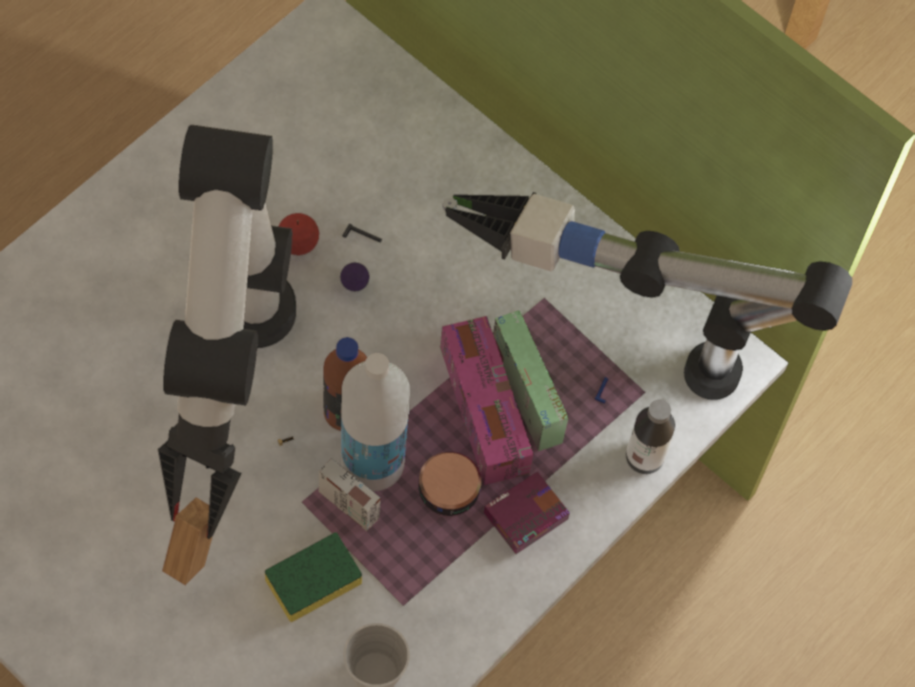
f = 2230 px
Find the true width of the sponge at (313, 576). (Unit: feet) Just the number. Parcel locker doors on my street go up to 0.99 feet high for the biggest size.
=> 0.3
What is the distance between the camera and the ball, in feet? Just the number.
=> 10.4
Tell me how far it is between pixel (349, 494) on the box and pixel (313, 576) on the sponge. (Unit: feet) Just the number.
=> 0.4
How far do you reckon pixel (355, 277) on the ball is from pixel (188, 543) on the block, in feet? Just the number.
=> 1.8
